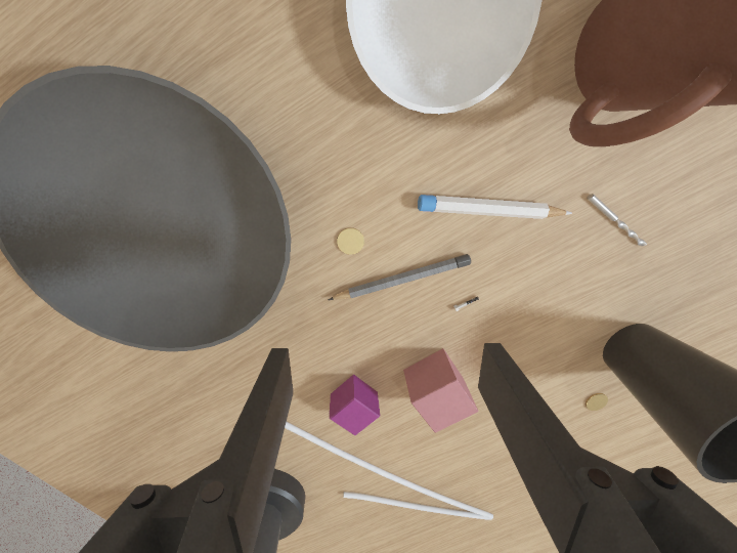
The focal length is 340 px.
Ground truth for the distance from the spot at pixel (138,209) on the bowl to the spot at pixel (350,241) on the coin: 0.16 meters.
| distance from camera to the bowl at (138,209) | 0.25 meters. |
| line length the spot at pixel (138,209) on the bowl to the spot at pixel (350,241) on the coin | 0.16 meters. |
